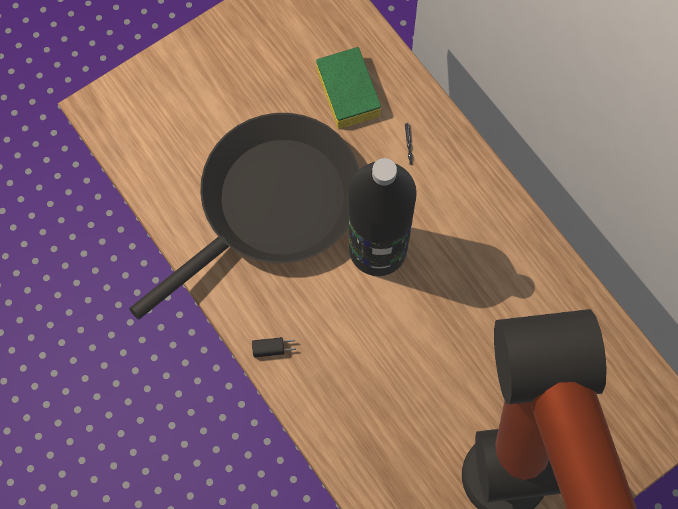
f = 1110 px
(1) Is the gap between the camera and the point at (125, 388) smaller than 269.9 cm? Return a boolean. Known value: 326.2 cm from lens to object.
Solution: false
